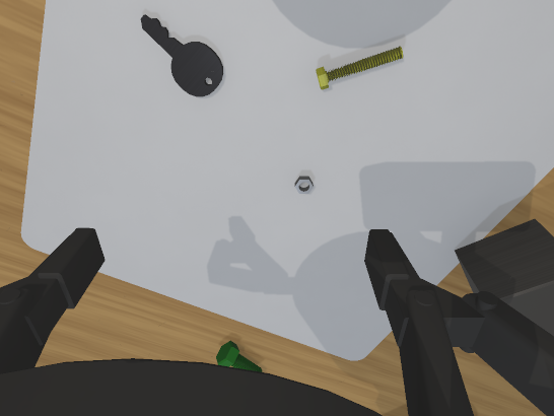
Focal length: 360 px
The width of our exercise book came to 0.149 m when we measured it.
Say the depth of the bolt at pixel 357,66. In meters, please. 0.179
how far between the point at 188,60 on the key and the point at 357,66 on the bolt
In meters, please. 0.084
